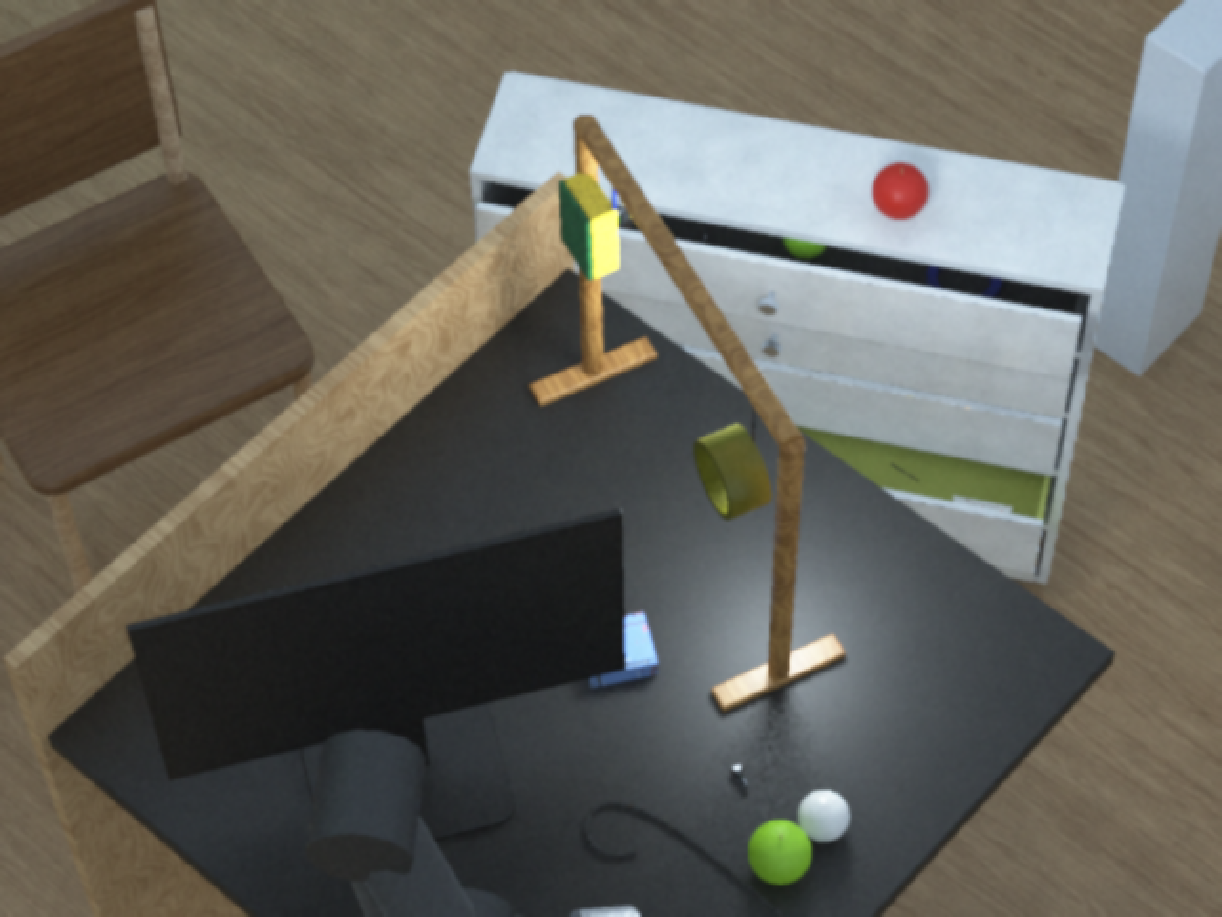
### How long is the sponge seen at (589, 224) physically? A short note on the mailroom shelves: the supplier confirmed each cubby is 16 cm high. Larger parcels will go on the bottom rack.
12 cm

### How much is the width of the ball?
5 cm

